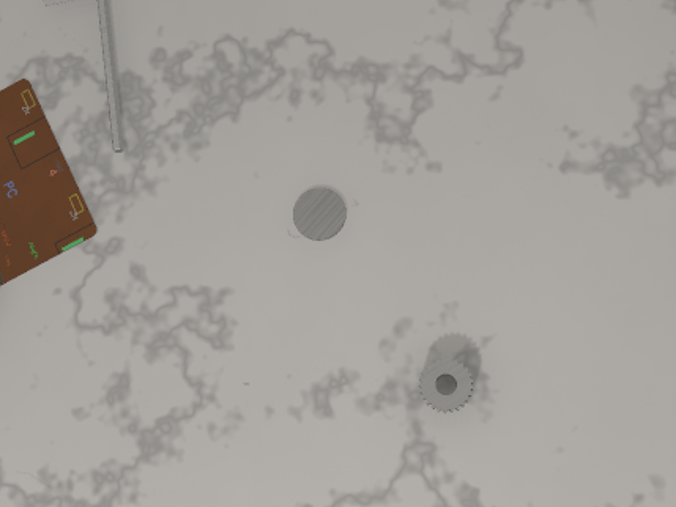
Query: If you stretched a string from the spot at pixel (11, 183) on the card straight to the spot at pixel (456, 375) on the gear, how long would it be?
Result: 22.1 centimeters
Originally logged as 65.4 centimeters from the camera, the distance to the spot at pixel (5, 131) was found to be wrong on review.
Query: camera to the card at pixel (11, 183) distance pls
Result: 39.2 centimeters
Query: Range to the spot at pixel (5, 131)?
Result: 39.8 centimeters
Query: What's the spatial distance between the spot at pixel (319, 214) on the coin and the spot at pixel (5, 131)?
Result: 15.5 centimeters
